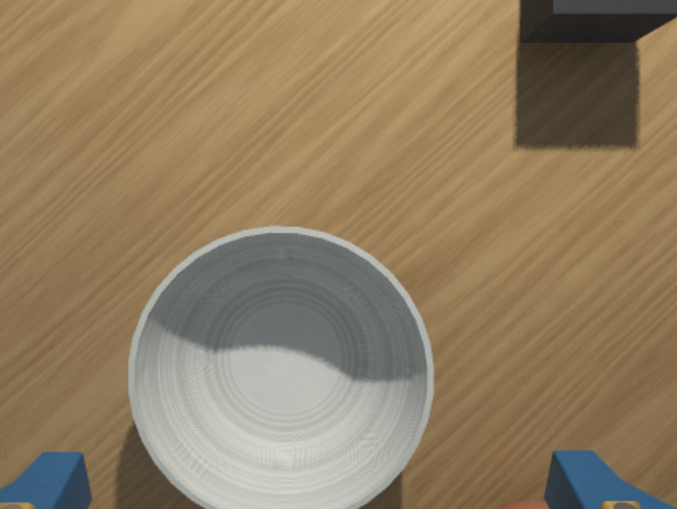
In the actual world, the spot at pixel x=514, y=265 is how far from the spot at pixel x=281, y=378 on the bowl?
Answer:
5.5in.
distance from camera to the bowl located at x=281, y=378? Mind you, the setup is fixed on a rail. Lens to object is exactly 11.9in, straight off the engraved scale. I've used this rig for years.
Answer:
11.9in.
